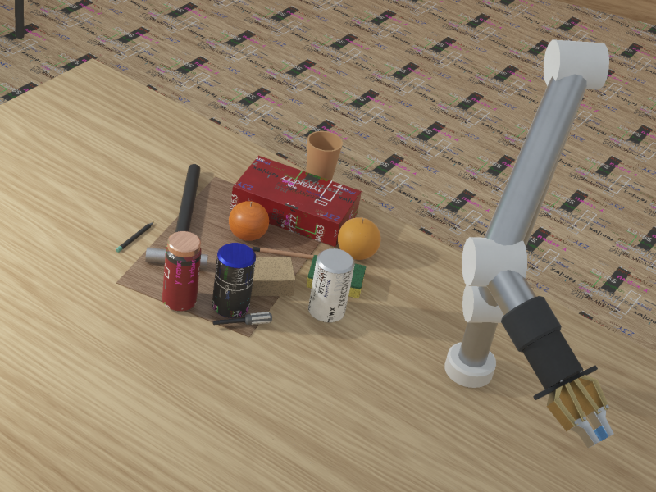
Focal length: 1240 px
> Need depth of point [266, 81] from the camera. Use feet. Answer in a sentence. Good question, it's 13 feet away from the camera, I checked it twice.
Point [266, 81] is at a depth of 13 feet.
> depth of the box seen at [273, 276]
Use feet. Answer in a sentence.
Along the camera's viewing axis, the box seen at [273, 276] is 7.1 feet out.
